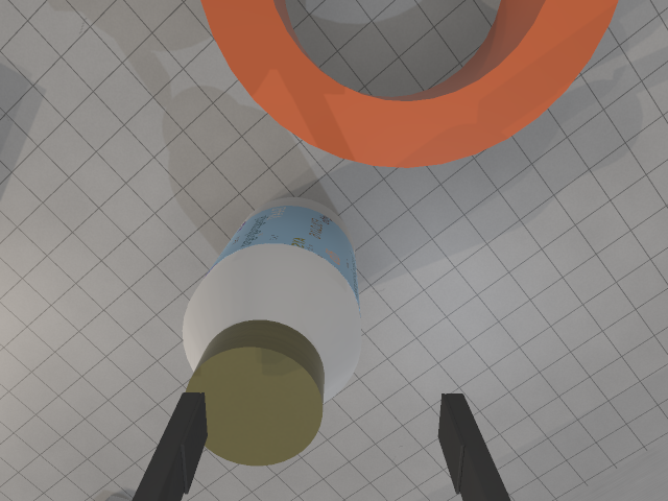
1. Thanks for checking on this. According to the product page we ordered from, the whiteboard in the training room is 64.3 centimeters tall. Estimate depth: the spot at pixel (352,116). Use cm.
Approx. 14.6 centimeters.
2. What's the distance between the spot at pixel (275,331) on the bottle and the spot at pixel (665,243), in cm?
Approx. 17.2 centimeters.
